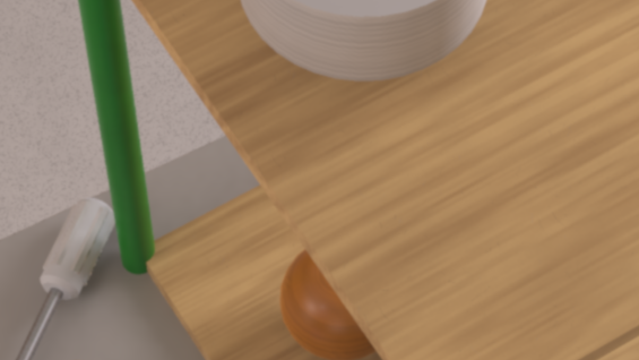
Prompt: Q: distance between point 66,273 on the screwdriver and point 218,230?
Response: 3.5 inches

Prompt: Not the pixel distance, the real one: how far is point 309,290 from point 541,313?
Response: 11.5 inches

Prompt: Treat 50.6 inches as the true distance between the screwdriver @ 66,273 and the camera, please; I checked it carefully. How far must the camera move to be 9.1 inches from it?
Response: 41.5 inches

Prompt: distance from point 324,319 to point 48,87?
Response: 51.7 inches

